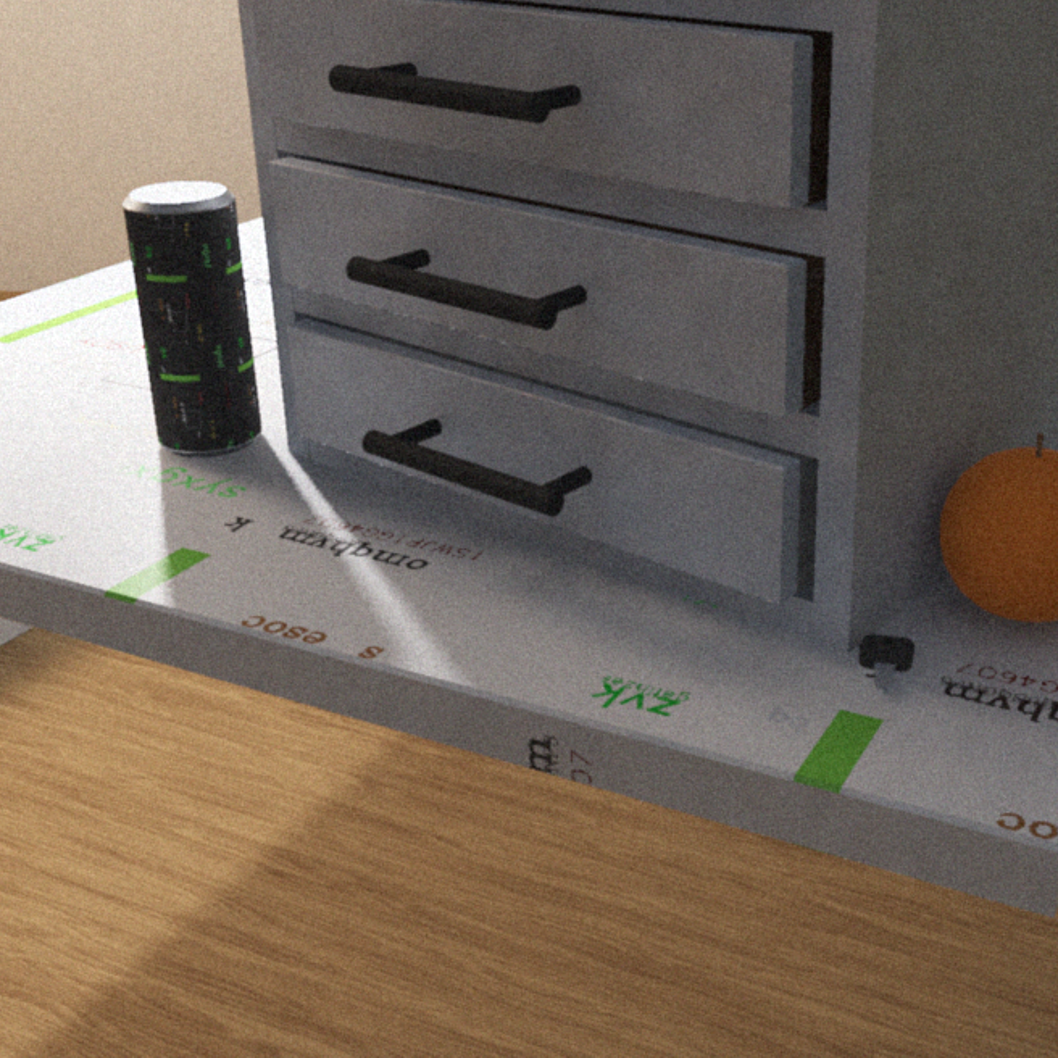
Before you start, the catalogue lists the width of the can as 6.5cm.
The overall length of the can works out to 17.6cm.
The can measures 6.5cm across.
